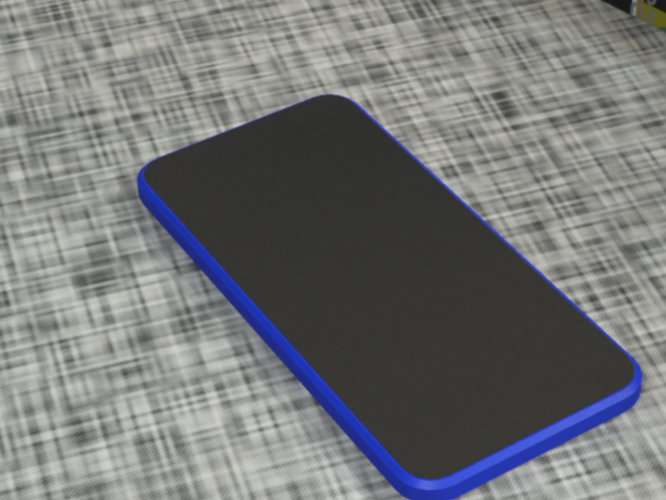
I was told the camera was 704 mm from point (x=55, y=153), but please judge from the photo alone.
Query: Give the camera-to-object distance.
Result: It's roughly 572 mm from the lens.
